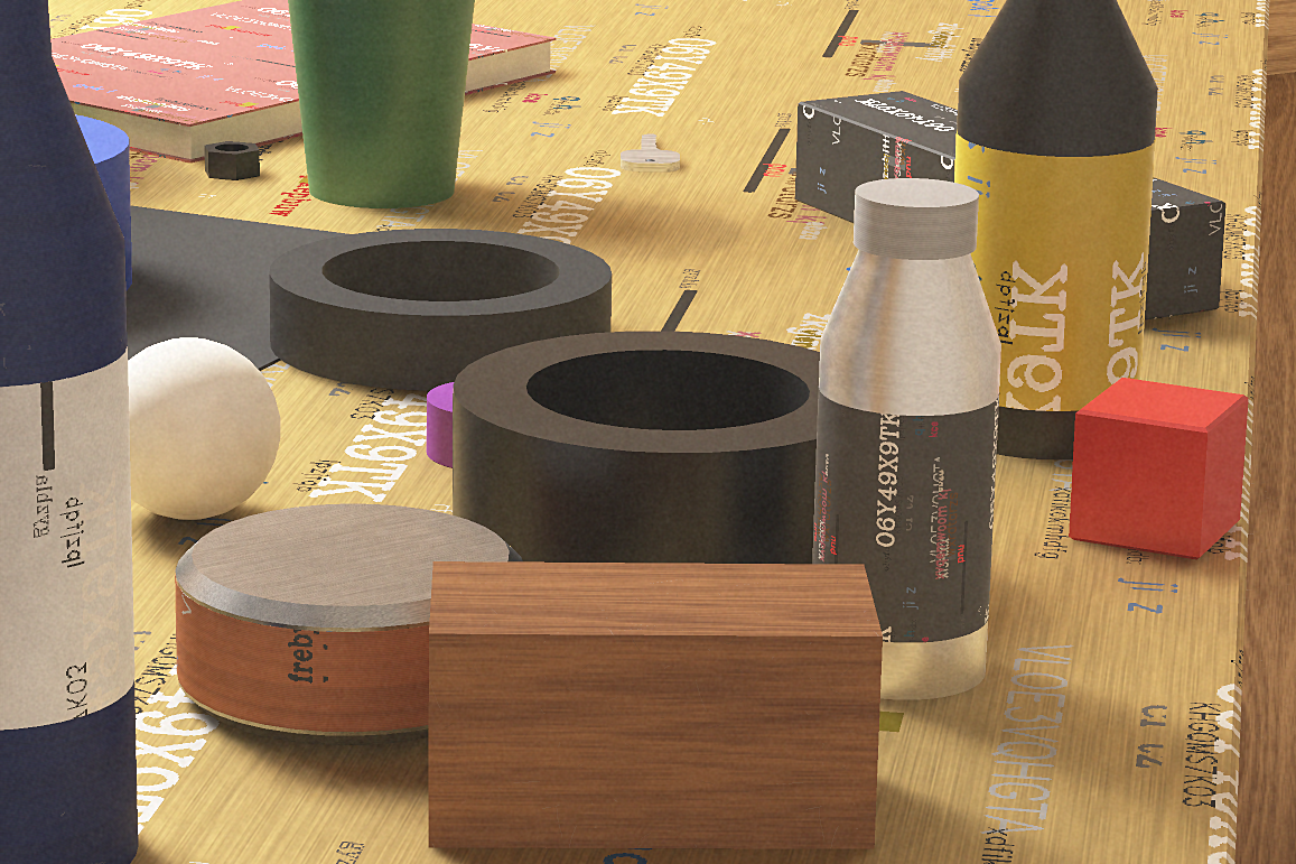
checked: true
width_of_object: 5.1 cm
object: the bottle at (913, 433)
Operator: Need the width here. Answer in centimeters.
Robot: 5.1 cm
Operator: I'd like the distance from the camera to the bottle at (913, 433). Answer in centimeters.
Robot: about 109.9 cm
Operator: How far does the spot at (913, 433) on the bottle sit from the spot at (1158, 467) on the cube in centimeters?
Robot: about 16.9 cm
